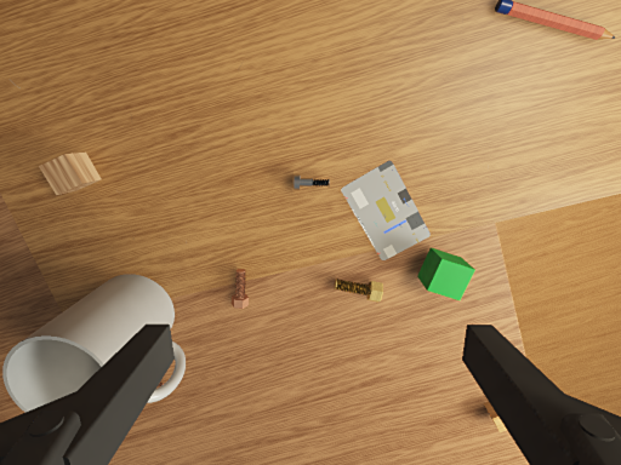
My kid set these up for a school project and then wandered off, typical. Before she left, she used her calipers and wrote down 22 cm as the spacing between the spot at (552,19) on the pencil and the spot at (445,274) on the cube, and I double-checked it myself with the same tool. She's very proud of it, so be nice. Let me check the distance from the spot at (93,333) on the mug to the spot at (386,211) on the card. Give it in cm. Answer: 26.3 centimeters
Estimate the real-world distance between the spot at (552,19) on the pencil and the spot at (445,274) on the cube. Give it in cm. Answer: 22 centimeters
